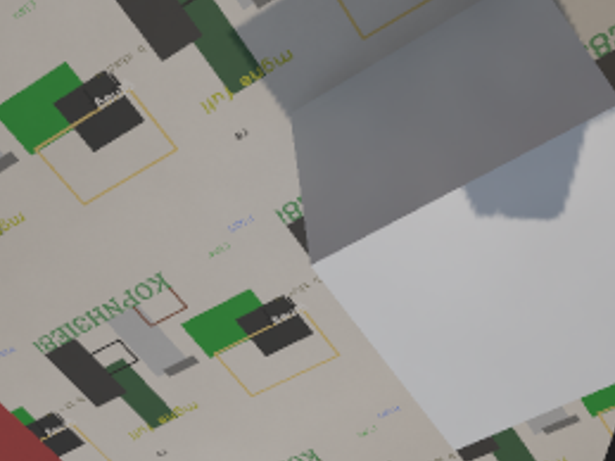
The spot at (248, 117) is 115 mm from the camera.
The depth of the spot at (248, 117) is 115 mm.
